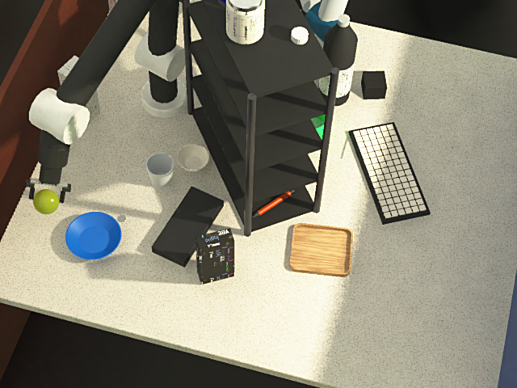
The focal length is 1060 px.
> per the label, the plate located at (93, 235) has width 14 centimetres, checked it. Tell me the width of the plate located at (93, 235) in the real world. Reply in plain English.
14 centimetres
